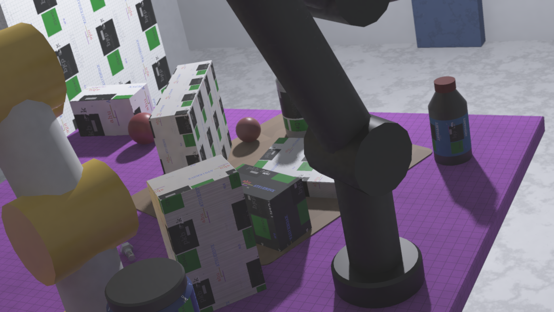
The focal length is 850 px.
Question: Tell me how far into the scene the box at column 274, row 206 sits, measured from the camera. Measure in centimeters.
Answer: Along the camera's viewing axis, the box at column 274, row 206 is 107.5 centimeters out.

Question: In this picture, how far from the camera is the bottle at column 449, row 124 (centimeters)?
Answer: The bottle at column 449, row 124 is at a depth of 119.2 centimeters.

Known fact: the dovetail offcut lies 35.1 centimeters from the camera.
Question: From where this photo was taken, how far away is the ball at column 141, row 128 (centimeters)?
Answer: Measured from the camera, the ball at column 141, row 128 is 147.2 centimeters away.

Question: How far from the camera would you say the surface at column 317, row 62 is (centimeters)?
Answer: Along the camera's viewing axis, the surface at column 317, row 62 is 82.2 centimeters out.

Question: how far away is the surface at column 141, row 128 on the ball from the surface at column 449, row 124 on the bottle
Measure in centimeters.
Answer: Straight-line distance, the surface at column 449, row 124 on the bottle to the surface at column 141, row 128 on the ball: 55.6 centimeters.

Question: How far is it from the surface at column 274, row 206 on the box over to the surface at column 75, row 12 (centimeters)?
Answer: A string stretched from the surface at column 274, row 206 on the box to the surface at column 75, row 12 would measure 164 centimeters.

